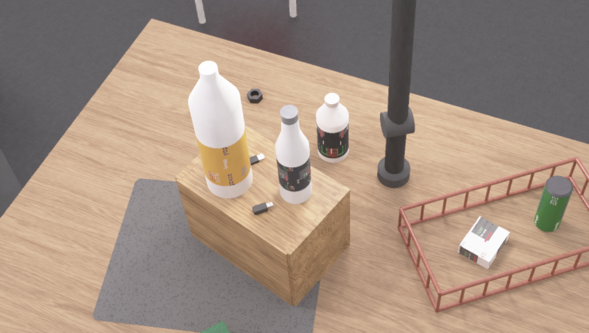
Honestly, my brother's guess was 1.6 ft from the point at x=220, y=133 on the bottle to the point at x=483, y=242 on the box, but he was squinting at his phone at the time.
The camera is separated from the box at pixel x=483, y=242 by 5.6 ft.
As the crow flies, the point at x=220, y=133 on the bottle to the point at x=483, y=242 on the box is 2 ft.
